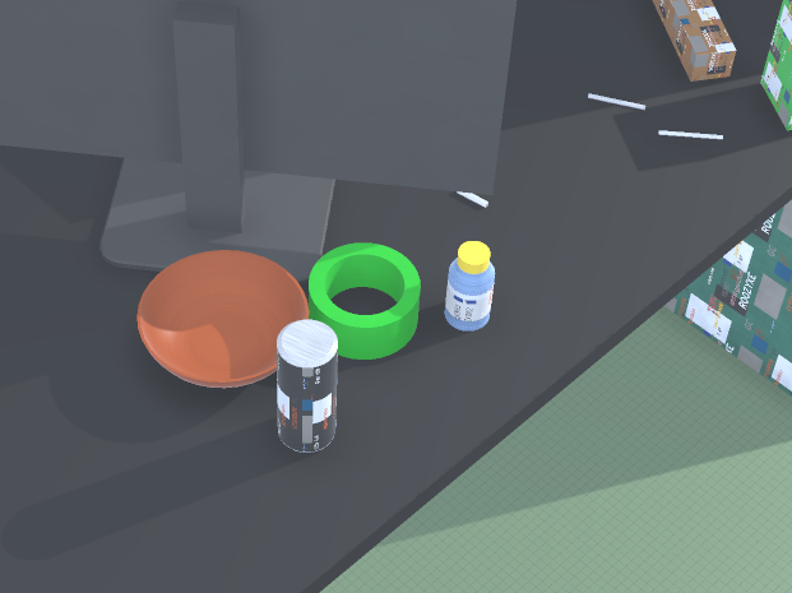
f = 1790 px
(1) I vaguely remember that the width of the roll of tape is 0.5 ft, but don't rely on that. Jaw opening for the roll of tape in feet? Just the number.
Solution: 0.3
